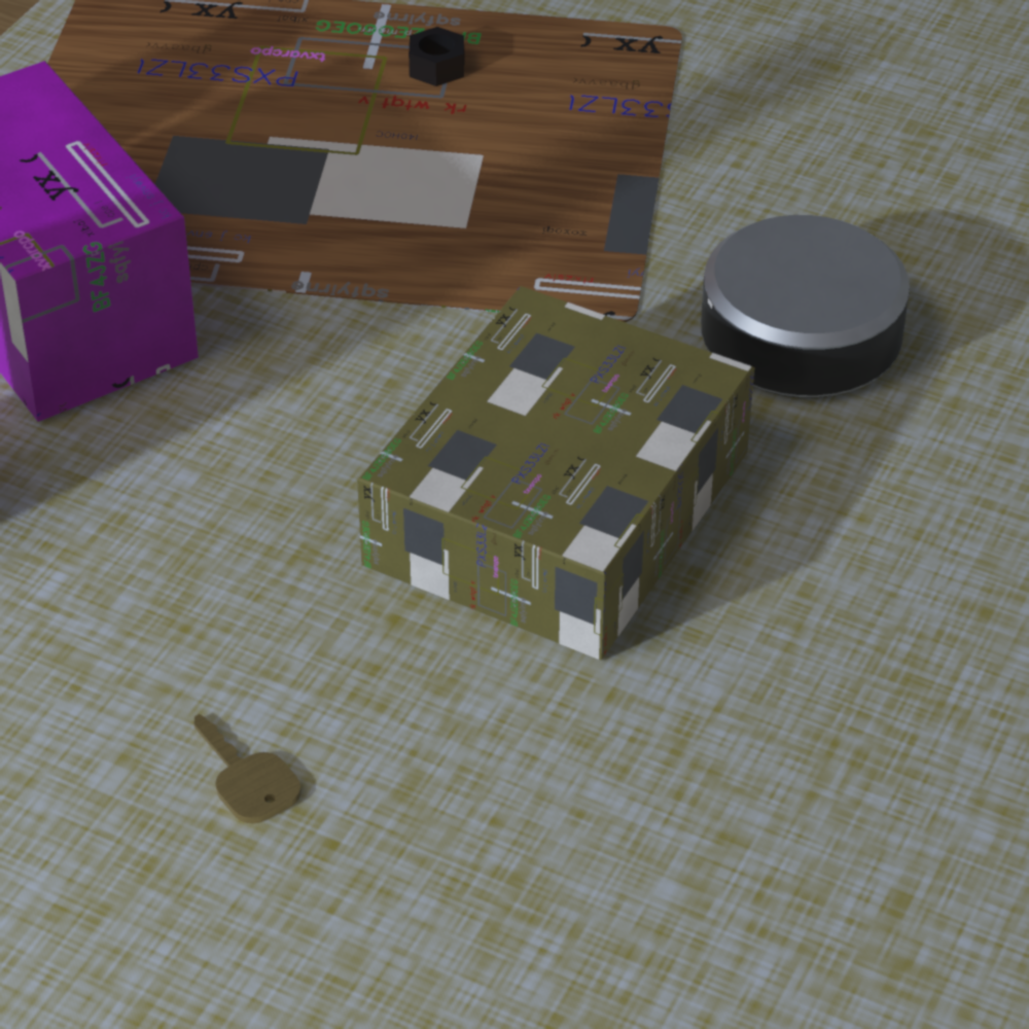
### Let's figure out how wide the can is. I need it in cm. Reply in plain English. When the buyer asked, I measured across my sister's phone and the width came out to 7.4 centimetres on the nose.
The physical width of the can comes out to 8 centimetres.

